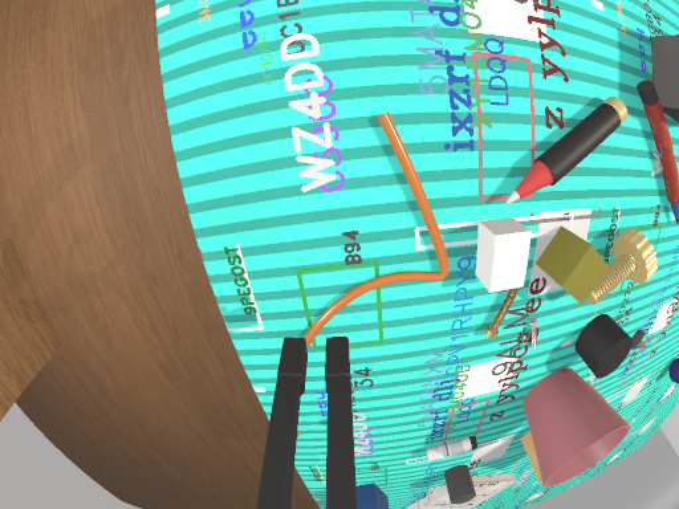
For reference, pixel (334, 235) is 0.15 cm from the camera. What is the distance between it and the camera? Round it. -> It looks closer to 0.15 meters, so I'd double-check that 0.15 cm.
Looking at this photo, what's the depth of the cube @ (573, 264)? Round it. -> Approx. 0.13 meters
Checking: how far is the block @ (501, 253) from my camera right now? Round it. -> Approx. 0.13 meters
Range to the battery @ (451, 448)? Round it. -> Approx. 0.23 meters
